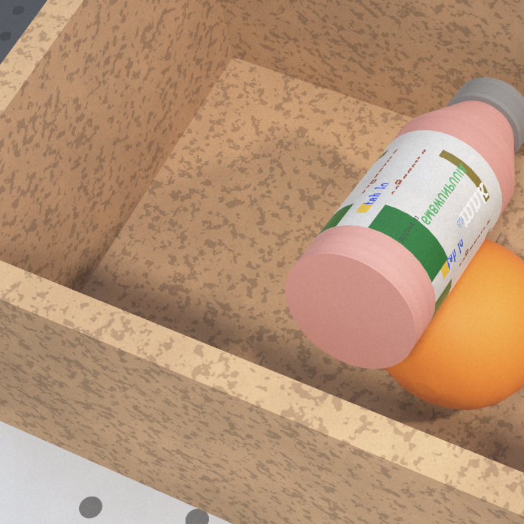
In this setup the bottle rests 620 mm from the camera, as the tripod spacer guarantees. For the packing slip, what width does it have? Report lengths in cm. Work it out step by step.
Depth = 62.0 cm (your figure)
Endpoints: (360, 180), (473, 256)
Size in pixels = sqrt((473 - 360)**2 + (256 - 180)**2) = 136 px
Focal length ~ 1540 px
Real size = depth * size in pixels / focal length = 62.0 * 136 / 1540 = 5.5 cm
